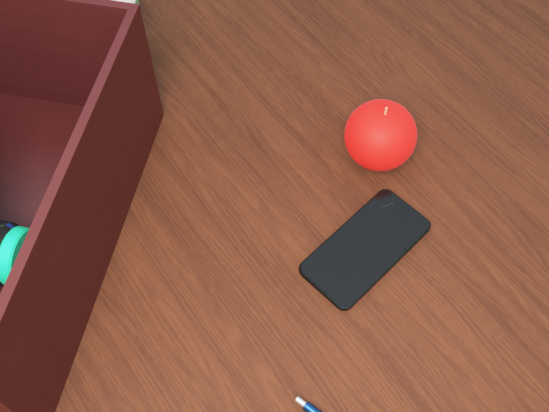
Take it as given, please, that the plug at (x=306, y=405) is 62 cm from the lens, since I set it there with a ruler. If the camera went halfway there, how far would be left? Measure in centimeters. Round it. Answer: 31 cm
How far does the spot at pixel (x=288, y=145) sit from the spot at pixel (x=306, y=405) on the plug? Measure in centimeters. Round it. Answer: 31 cm
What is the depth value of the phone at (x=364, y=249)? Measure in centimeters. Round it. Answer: 71 cm
